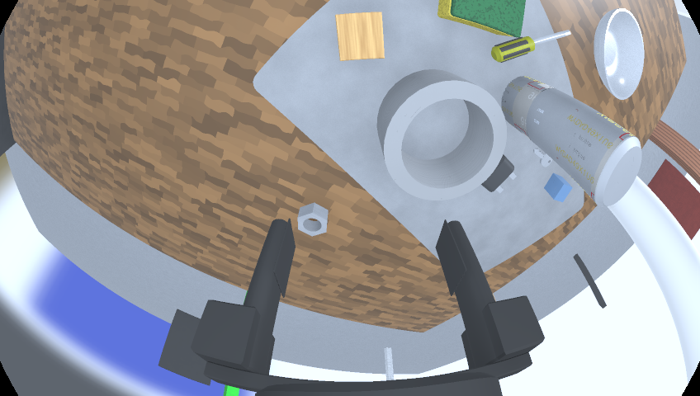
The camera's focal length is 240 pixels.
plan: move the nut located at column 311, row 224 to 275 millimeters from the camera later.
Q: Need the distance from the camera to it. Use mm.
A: 274 millimeters.
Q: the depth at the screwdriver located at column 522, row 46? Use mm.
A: 137 millimeters.
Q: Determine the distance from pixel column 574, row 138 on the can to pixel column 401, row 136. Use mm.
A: 122 millimeters.
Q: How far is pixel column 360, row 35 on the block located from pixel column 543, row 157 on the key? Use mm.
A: 242 millimeters.
